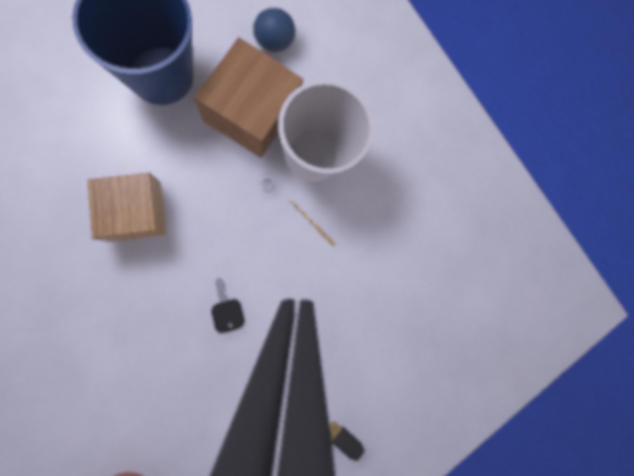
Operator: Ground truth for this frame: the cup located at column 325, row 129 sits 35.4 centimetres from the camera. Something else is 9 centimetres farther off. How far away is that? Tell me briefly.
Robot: Going by the figure you gave, it's 44.4 centimetres.
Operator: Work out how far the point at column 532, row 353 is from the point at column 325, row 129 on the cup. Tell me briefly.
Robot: 23.9 centimetres
